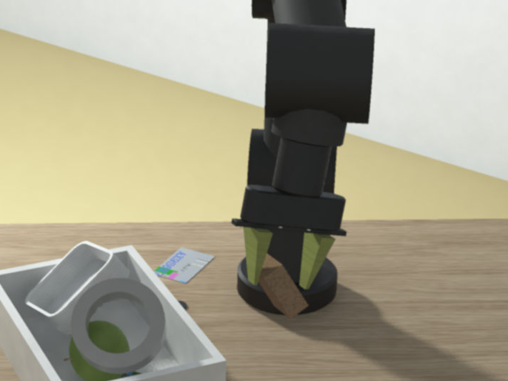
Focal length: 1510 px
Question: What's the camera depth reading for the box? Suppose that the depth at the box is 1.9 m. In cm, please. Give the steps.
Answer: Depth = 190.0 cm, as given
There's nothing to calculate: the depth is 190.0 cm.
